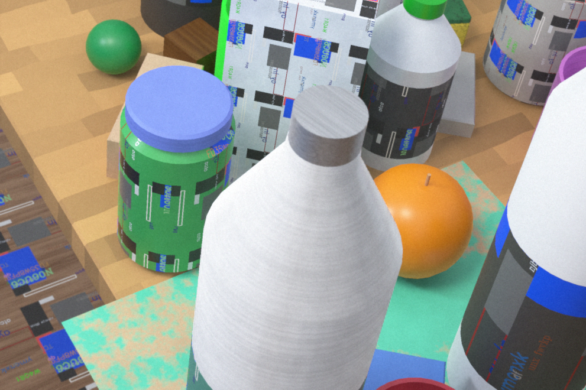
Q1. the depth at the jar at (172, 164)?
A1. 26.5 in.

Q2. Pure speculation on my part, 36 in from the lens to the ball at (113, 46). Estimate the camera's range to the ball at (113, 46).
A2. 33.5 in.

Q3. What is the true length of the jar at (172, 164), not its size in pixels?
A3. 5.6 in.

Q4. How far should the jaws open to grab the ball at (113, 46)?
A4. 1.6 in.

